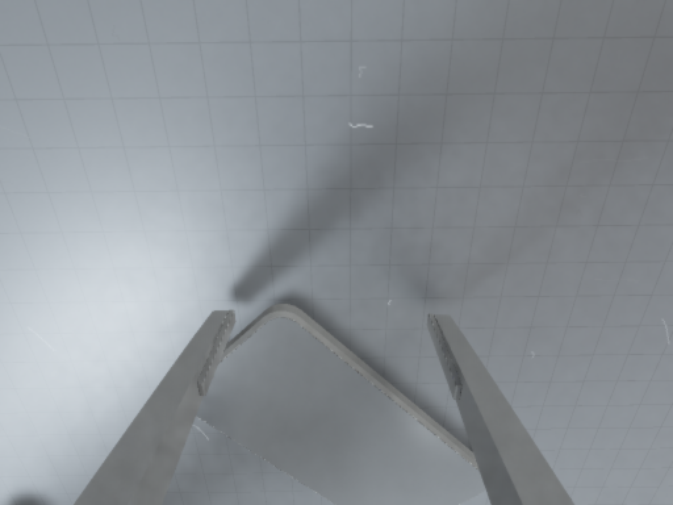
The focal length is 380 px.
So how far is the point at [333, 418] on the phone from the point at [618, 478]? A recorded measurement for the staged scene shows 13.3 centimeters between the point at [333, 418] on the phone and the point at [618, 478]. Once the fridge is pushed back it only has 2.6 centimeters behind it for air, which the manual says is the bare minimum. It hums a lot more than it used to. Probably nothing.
13.3 centimeters
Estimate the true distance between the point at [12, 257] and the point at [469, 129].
14.3 centimeters
